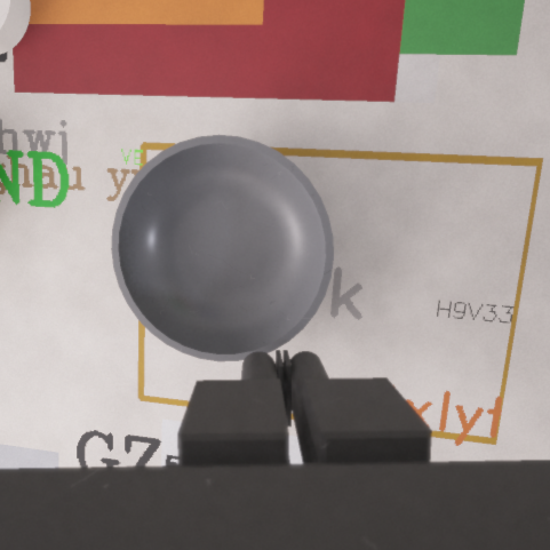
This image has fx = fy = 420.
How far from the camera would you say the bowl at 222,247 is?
0.18 meters.

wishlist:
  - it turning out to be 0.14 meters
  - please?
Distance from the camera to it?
0.18 meters.

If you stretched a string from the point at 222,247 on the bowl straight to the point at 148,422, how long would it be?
0.094 meters.

